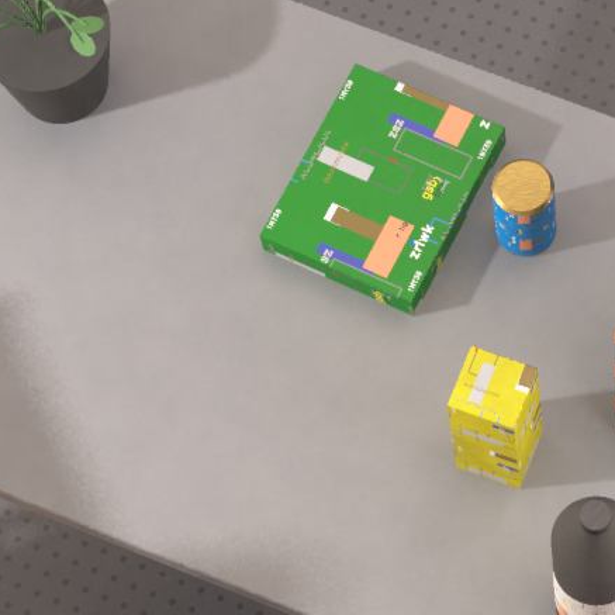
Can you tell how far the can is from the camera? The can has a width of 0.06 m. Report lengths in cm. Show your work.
Real span ≈ 6.0 cm (your figure)
Edges: (495, 209), (555, 206)
Apparent span = sqrt((555 - 495)^2 + (209 - 206)^2) = 60 px
Focal length ≈ 3140 px
Depth = focal length * real span / apparent span = 3140 * 6.0 / 60 = 314.0 cm
